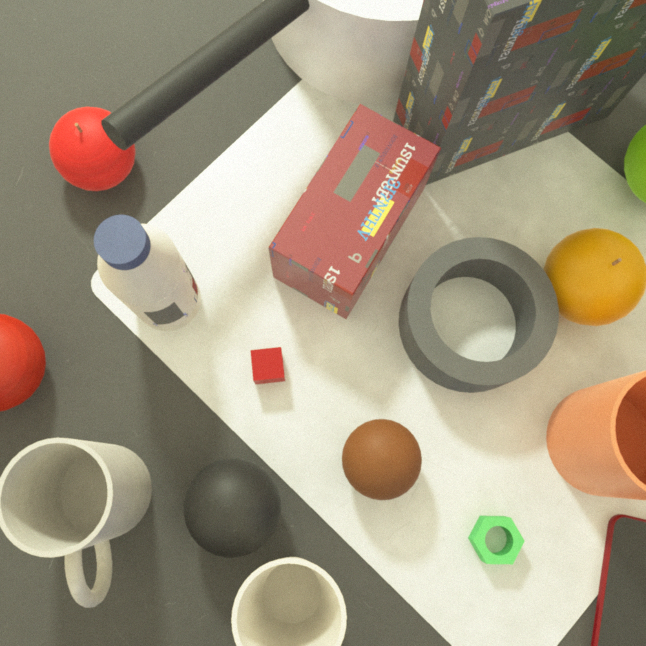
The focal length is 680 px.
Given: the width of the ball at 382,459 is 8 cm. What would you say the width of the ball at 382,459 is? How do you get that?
Physical size = 8.0 cm (given)
There's nothing to calculate: the width is 8.0 cm.
